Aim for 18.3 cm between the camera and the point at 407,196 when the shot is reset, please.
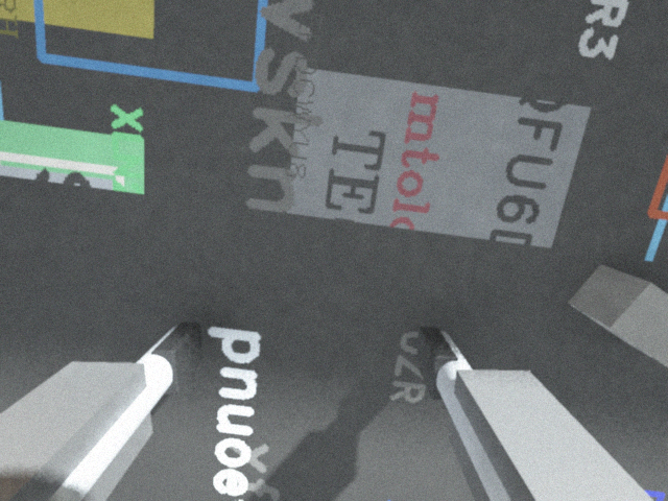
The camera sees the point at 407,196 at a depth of 14.4 cm.
